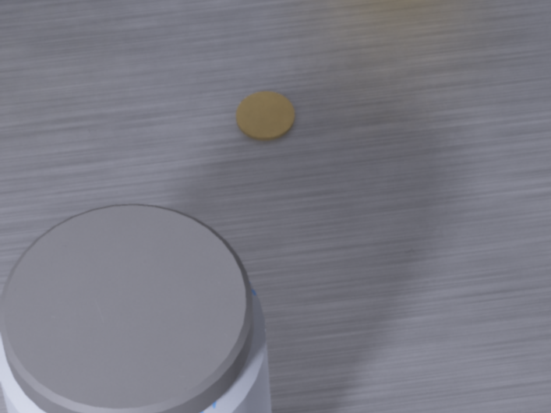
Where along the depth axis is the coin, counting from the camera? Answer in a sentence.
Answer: It's about 957mm away.
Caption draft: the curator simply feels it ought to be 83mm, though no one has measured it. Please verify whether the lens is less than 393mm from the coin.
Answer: no
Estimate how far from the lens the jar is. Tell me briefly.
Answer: About 752mm.
